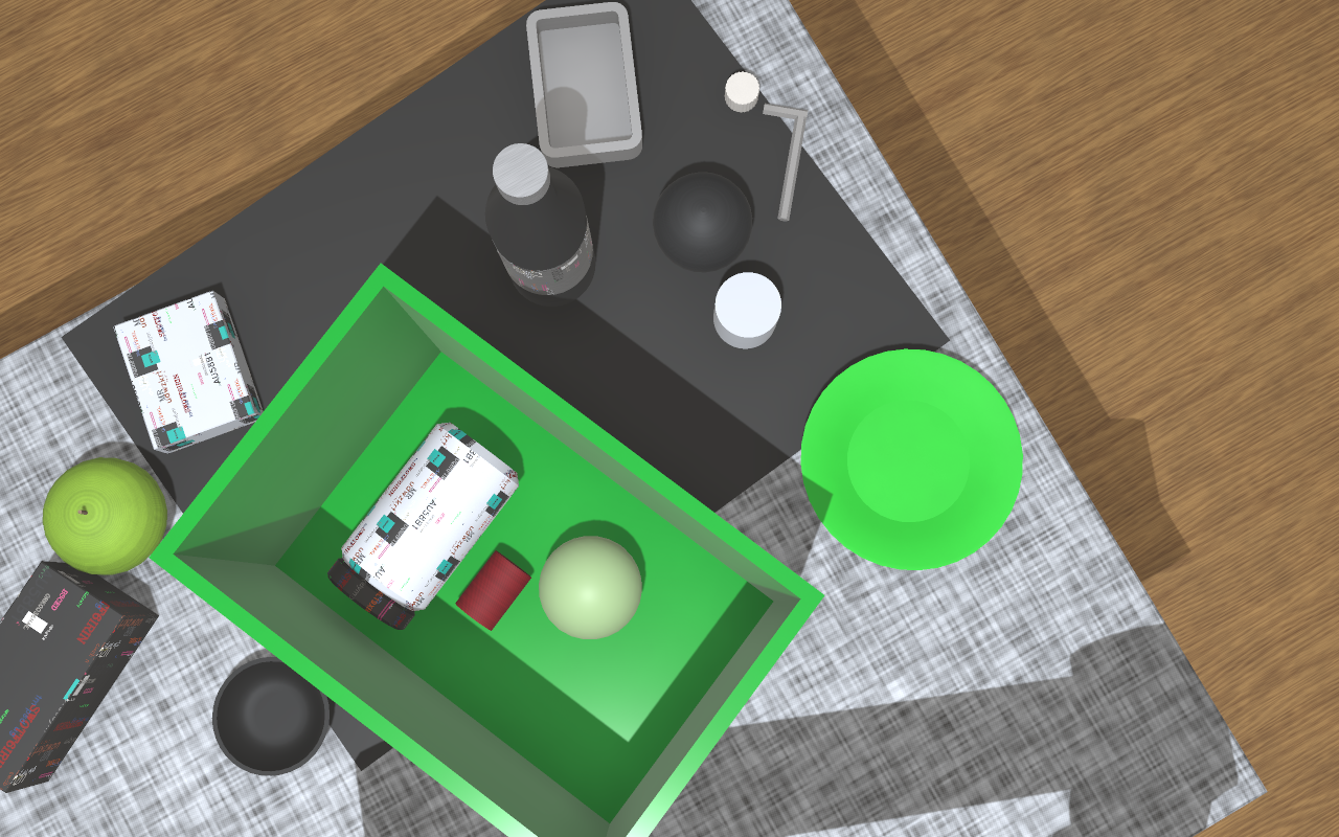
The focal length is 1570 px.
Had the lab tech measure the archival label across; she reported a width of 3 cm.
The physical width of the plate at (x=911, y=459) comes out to 14.7 cm.
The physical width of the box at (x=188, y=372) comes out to 7.5 cm.
